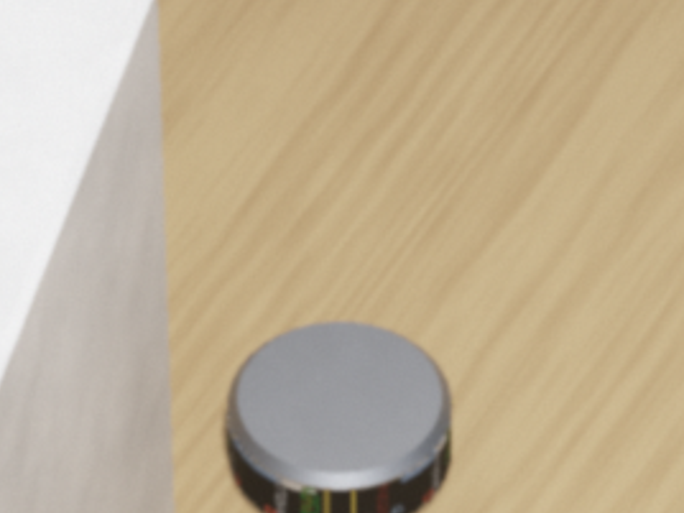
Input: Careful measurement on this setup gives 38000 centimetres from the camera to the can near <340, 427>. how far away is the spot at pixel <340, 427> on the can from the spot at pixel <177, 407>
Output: 8 centimetres
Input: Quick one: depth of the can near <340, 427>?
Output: I think there's been a mix-up: it looks like 250 centimetres, not 38000 centimetres.
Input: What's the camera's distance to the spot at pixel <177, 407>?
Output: 256 centimetres
